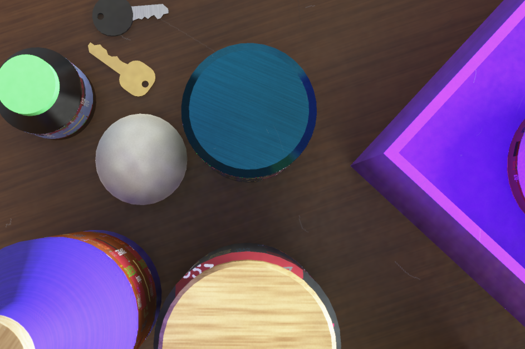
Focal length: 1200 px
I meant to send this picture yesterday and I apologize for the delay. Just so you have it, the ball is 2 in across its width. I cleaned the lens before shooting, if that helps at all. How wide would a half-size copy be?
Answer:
1 in
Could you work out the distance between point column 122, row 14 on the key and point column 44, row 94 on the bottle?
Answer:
4.6 in
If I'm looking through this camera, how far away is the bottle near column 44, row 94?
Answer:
23.8 in
